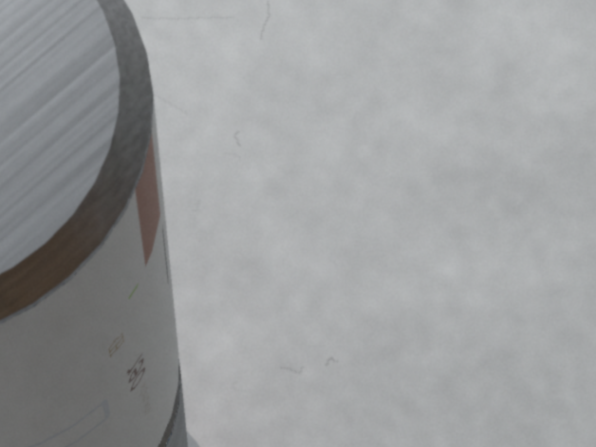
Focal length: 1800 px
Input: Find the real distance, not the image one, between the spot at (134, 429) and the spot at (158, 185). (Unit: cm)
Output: 6.8 cm
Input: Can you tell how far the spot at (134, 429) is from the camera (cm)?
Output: 30.5 cm
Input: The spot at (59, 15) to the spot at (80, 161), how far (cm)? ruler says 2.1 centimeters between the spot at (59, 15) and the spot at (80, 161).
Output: 2.1 cm
